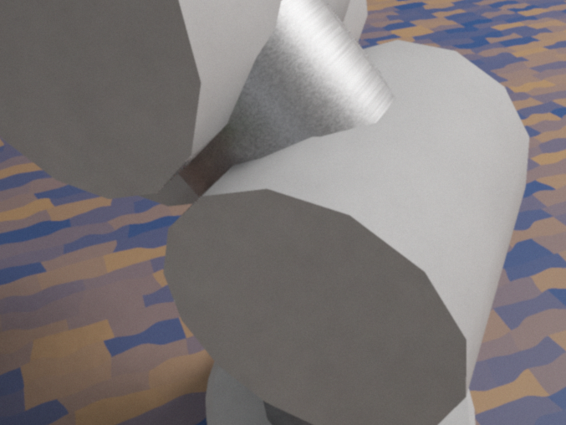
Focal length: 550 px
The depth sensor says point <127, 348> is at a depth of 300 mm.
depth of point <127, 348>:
300 mm
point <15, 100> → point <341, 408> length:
130 mm
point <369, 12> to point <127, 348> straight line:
558 mm
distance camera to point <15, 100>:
153 mm
